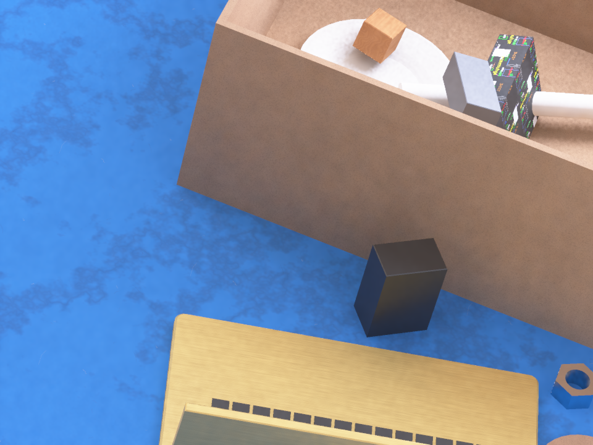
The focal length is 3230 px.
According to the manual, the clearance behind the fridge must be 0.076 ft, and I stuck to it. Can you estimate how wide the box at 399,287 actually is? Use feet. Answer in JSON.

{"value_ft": 0.3}

